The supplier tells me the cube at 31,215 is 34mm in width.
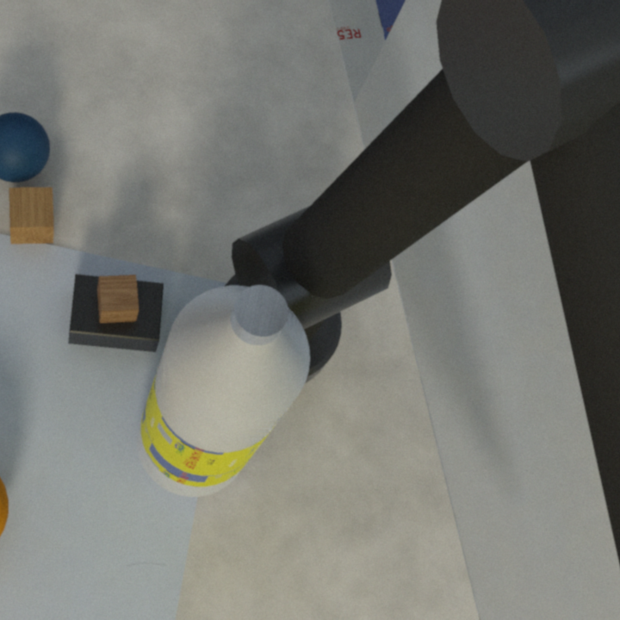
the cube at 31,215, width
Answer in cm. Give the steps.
True size: about 3.4 cm (from the question)
No estimate is needed, so the answer is 3.4 cm.
